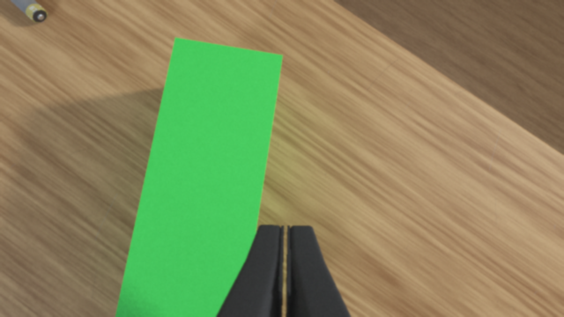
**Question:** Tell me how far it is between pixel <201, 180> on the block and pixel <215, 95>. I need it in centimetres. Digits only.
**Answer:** 4

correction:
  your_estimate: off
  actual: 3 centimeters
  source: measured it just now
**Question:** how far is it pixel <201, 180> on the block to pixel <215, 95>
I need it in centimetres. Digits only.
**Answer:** 3

